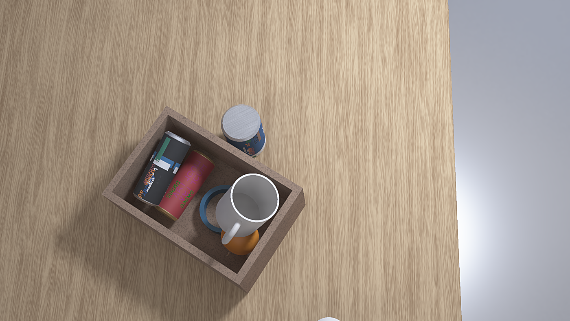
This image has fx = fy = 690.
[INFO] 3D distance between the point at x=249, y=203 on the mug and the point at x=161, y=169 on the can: 0.17m
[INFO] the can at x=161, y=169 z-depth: 1.24m
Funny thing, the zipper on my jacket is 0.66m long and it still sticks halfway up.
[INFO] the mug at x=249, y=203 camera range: 1.24m
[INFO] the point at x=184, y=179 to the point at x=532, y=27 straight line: 1.3m
